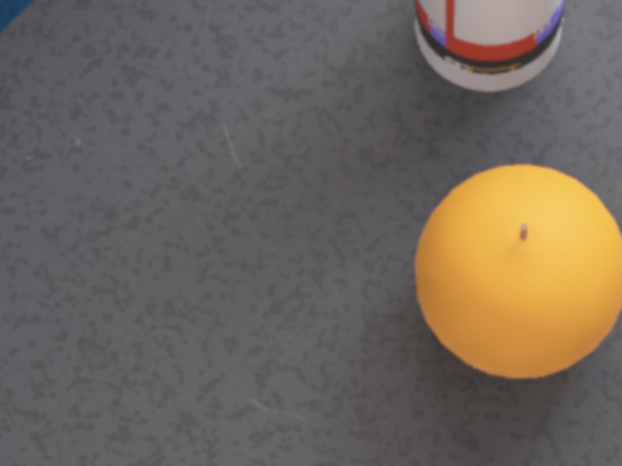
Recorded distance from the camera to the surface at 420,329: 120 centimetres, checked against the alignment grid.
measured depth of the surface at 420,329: 120 centimetres
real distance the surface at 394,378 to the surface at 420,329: 2 centimetres
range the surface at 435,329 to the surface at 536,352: 4 centimetres
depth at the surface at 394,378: 119 centimetres
